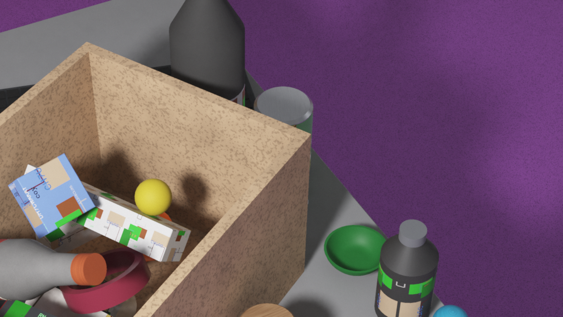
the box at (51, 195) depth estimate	120.8 centimeters
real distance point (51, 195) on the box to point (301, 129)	36.1 centimeters
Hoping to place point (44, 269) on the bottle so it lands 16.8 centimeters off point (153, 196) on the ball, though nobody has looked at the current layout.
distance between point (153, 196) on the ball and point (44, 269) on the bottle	16.9 centimeters
